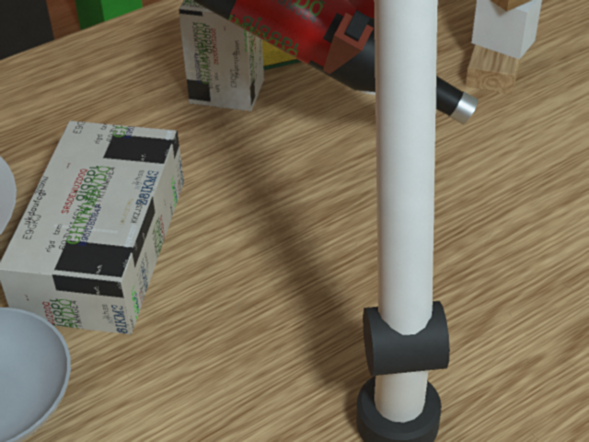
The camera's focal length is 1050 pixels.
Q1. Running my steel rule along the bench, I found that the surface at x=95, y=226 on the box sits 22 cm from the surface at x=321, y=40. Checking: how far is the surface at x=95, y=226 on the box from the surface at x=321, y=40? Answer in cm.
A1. 22

